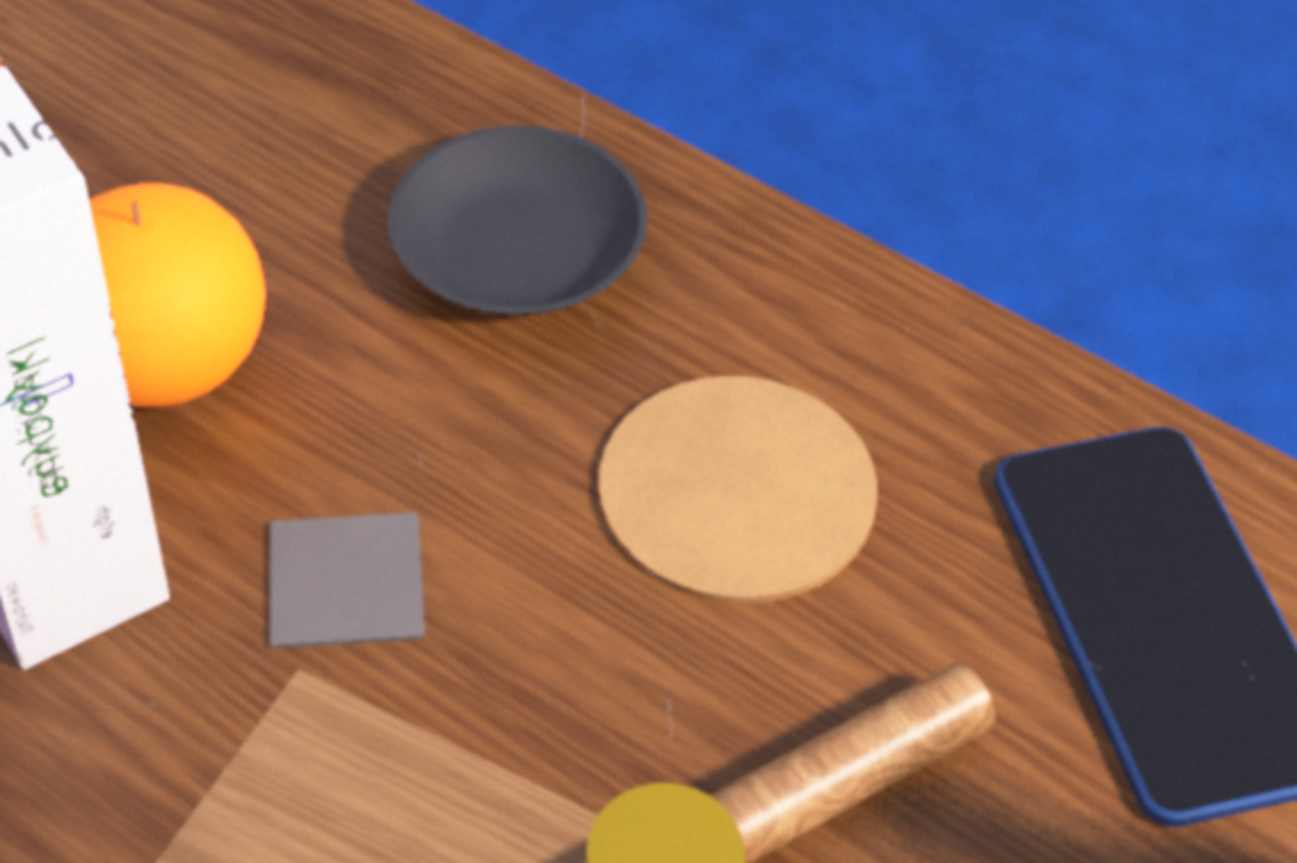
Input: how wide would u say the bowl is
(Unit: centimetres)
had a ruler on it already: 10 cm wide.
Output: 10 cm wide.
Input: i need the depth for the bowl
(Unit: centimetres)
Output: The camera is 96.5 cm from the bowl.
